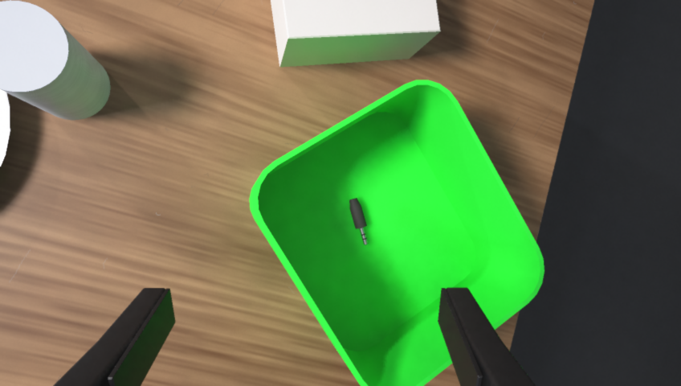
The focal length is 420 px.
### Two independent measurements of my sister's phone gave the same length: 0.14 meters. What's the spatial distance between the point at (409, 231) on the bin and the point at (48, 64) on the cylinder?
Around 0.26 meters, point to point.

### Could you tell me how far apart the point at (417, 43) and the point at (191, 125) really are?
~0.177 meters

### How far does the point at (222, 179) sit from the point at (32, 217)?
approx 0.125 meters

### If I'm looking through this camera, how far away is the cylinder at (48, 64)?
Looks like 0.222 meters.

